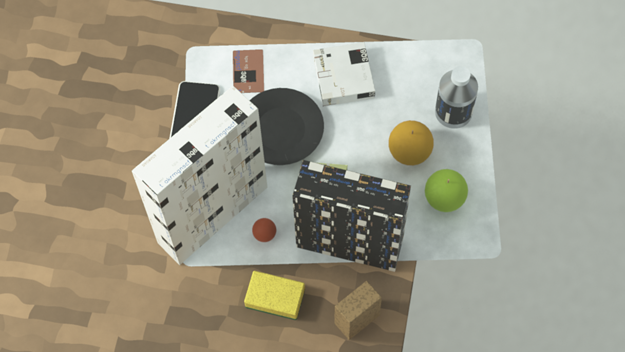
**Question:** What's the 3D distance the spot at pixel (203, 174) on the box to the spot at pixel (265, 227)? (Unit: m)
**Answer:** 0.21 m

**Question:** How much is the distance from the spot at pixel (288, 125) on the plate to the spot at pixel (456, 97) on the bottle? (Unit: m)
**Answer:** 0.29 m

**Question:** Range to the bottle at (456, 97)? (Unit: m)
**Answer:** 1.98 m

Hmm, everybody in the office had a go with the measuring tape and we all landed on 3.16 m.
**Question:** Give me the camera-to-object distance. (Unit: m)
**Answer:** 3.16 m

